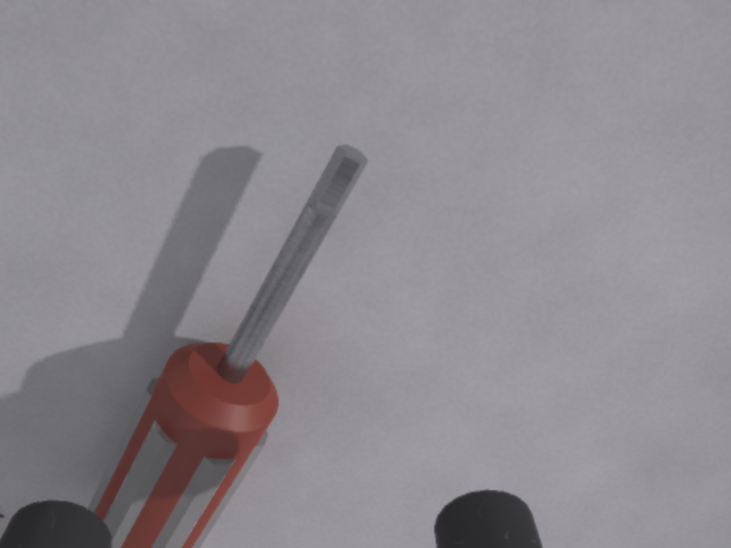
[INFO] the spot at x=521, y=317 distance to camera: 0.13 m
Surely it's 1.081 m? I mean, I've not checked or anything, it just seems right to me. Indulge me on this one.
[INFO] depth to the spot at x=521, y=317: 0.13 m
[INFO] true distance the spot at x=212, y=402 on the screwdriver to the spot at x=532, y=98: 0.07 m
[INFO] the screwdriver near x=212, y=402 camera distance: 0.114 m
